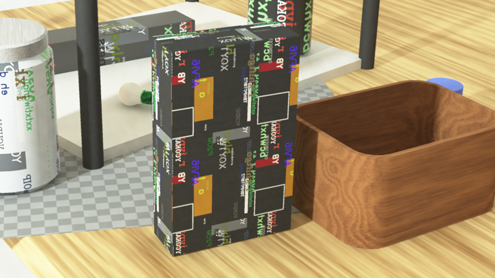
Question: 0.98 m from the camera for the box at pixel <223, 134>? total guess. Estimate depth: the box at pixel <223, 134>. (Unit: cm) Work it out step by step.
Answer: True size ≈ 11.0 cm
Edge pixels: (153, 139), (295, 137)
Apparent size = √((295 − 153)² + (139 − 137)²) = 142 px
Focal length ≈ 940 px
Distance from the camera = focal length × true size ÷ apparent size = 940 × 11.0 ÷ 142 = 72.8 cm
